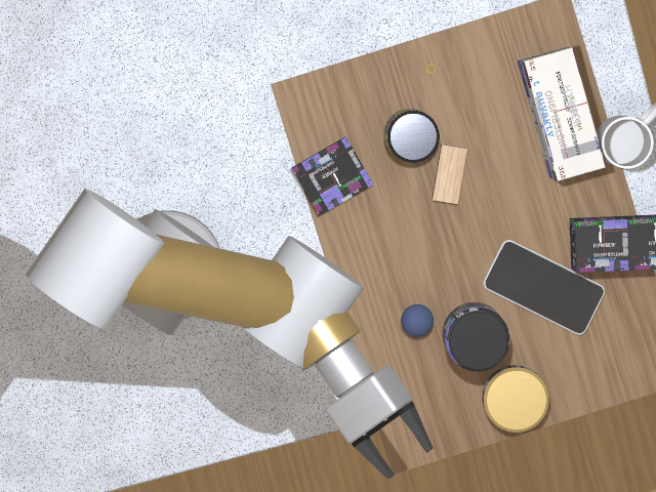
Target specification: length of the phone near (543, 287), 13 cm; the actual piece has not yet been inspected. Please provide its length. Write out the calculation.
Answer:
Distance from the camera ≈ 369.6 cm
Opposite edges: (493, 261), (594, 312)
Size in the image = √((594 - 493)² + (312 - 261)²) = 113 px
Focal length ≈ 2840 px
True size = distance from the camera · size in the image / focal length = 369.6 · 113 / 2840 = 14.7 cm
